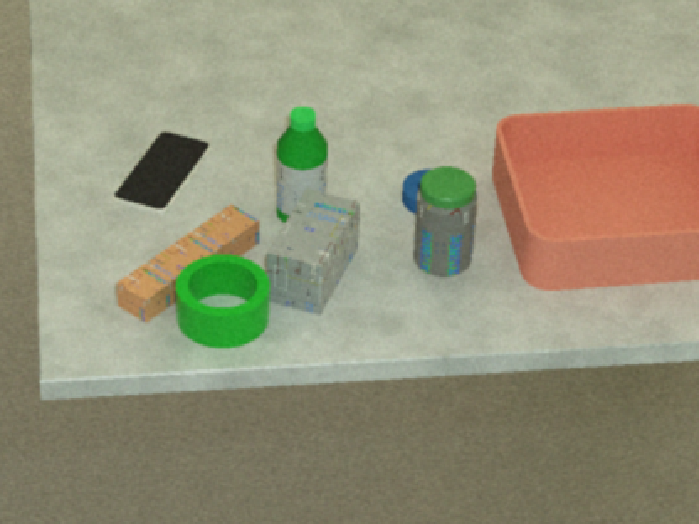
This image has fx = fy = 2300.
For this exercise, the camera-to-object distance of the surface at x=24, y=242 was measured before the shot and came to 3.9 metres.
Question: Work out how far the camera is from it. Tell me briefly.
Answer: Depth: 3.9 metres.

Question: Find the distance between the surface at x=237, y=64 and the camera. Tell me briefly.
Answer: That's 2.91 metres.

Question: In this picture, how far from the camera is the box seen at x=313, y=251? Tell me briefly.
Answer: The camera is 2.53 metres from the box seen at x=313, y=251.

